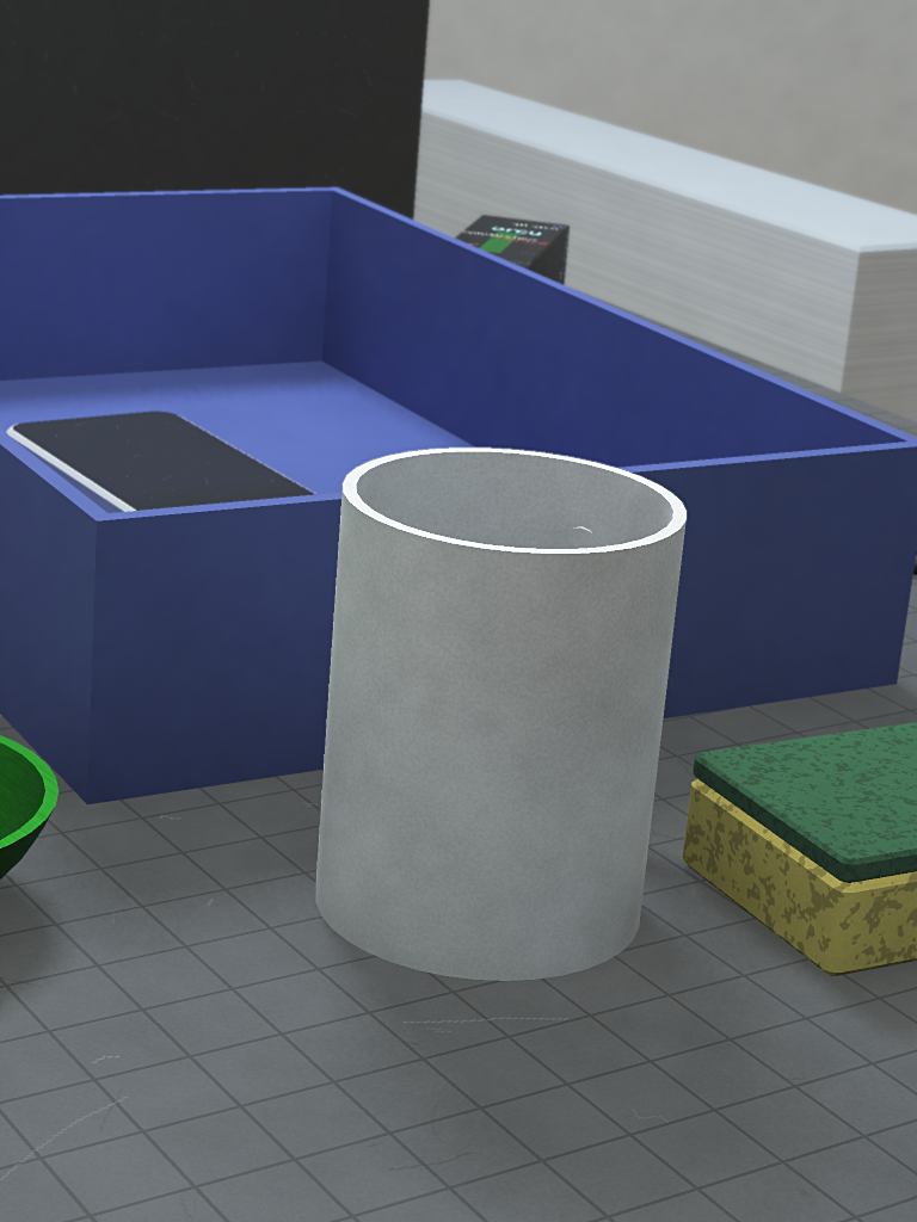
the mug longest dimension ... 13 cm
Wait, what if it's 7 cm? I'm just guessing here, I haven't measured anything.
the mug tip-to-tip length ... 13 cm
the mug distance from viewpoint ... 55 cm
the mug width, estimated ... 8 cm
